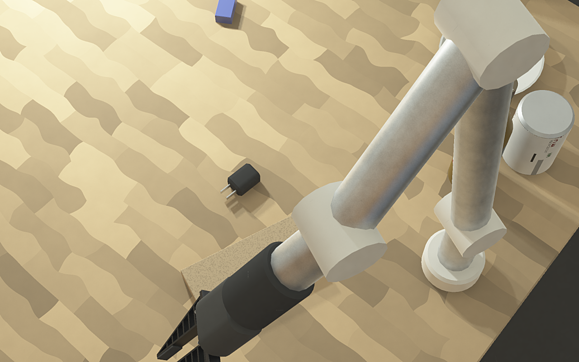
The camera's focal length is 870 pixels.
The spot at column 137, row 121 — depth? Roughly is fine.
50 in
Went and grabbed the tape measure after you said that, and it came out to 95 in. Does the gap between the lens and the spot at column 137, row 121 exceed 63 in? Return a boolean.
true
